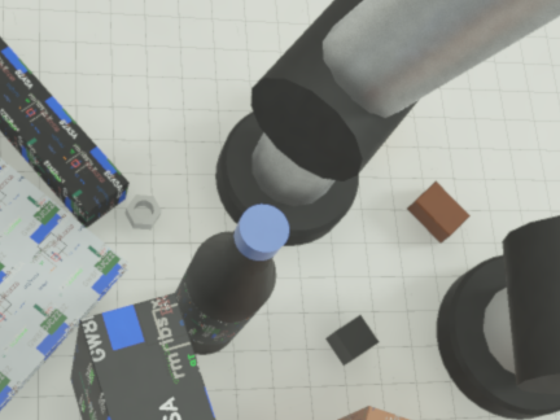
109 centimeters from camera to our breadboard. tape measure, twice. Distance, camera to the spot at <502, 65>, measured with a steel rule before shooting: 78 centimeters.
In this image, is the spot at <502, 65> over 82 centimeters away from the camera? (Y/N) N
